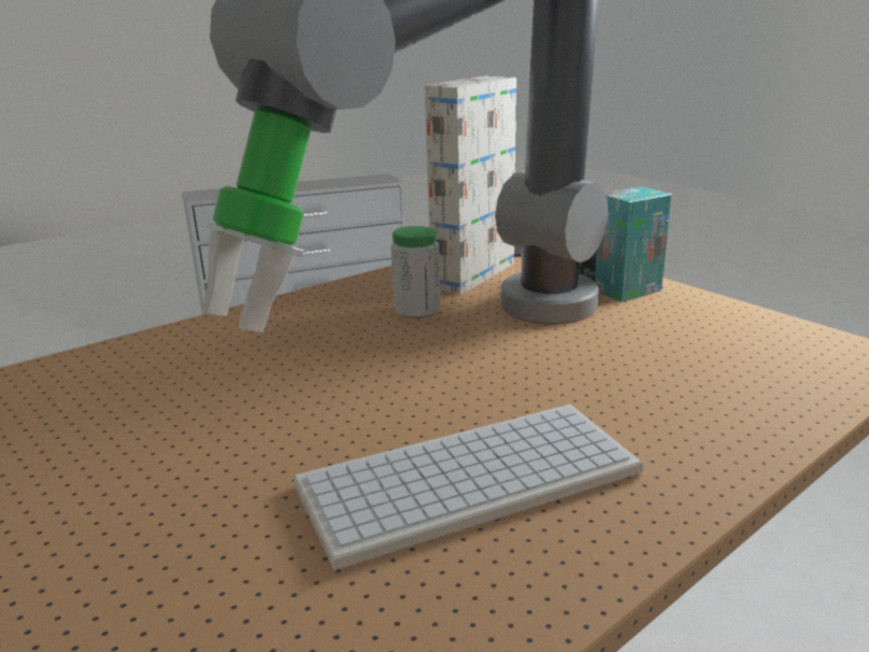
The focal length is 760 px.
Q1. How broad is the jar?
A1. Approximately 64 mm

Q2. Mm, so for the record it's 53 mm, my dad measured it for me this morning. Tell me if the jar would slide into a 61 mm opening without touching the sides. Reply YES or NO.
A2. YES

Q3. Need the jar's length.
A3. Approximately 107 mm

